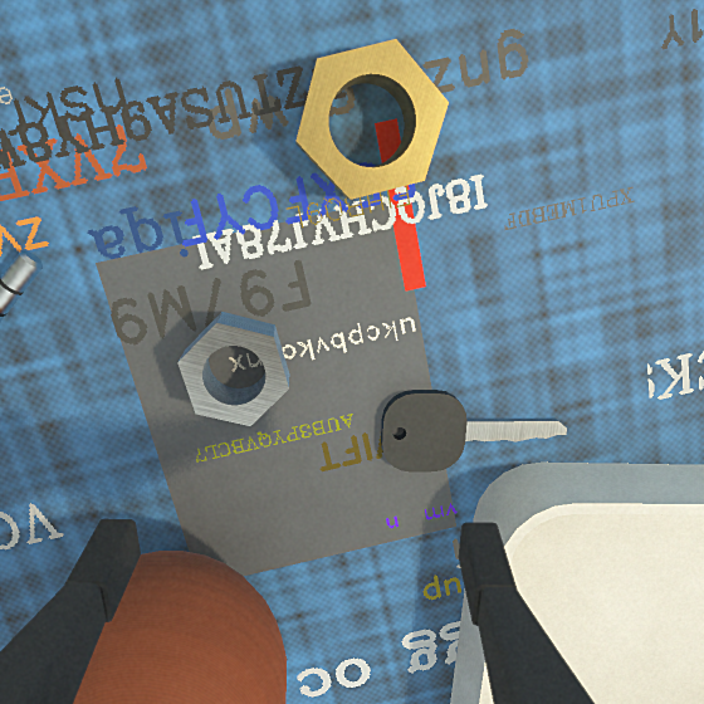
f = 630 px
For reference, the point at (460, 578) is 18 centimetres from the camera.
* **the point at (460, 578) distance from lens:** 18 centimetres
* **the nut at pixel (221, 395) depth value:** 15.1 centimetres
